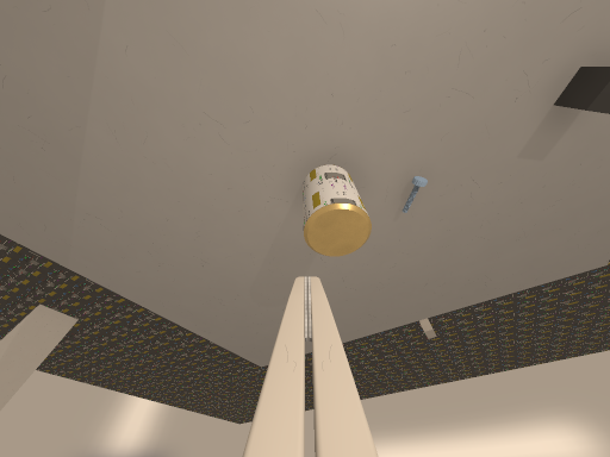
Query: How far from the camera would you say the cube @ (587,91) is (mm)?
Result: The camera is 229 millimeters from the cube @ (587,91).
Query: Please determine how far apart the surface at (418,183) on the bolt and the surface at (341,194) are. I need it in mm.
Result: About 143 millimeters.
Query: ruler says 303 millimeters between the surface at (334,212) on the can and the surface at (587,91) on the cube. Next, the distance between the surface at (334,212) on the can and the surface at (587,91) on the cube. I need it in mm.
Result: The stated value is 303 millimeters.
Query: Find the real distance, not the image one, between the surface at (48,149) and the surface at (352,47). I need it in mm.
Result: It comes to 392 millimeters.
